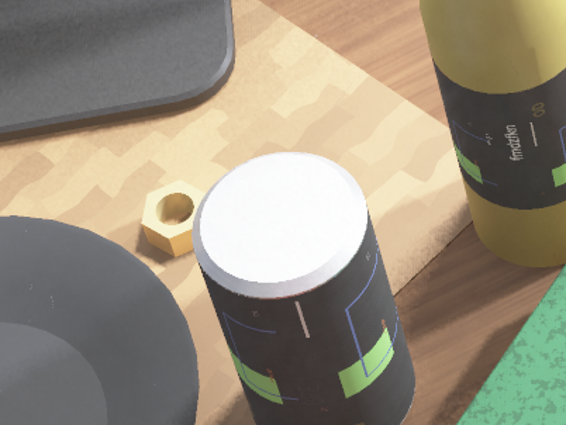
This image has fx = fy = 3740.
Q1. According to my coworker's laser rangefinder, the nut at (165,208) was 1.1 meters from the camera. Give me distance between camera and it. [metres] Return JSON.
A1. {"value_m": 1.1}

